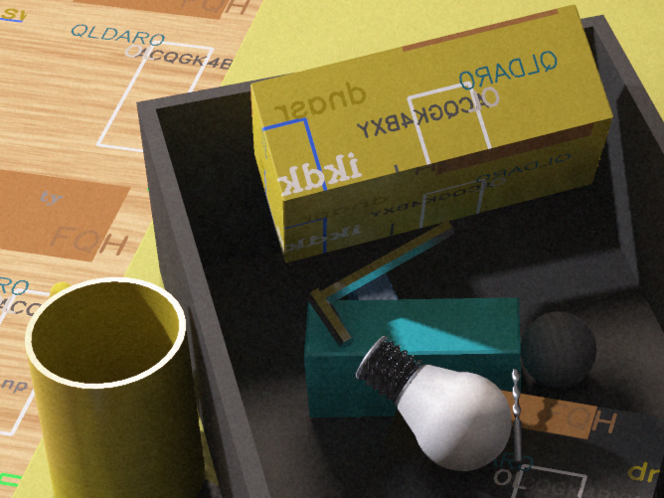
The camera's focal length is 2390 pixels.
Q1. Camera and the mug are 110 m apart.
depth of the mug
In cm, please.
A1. That 110 m doesn't fit this picture. I'd estimate 113.8 cm.

